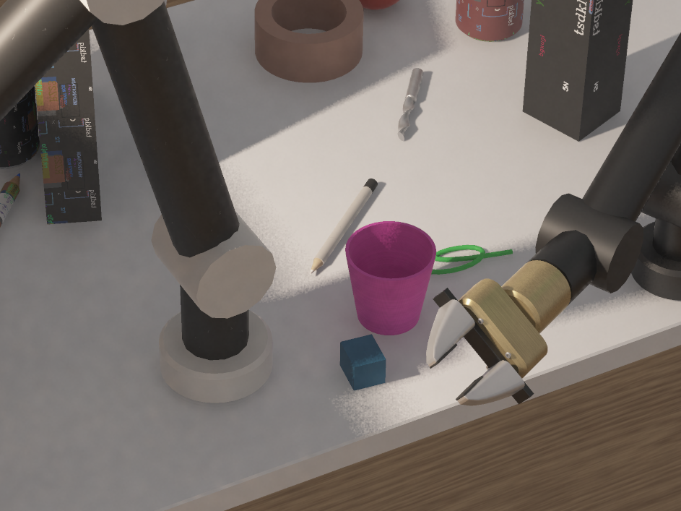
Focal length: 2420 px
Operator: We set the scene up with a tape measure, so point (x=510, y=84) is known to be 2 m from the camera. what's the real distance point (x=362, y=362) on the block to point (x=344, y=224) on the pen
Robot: 0.17 m.
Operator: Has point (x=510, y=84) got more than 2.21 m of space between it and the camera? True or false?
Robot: False.
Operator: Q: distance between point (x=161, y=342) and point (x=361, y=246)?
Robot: 0.17 m.
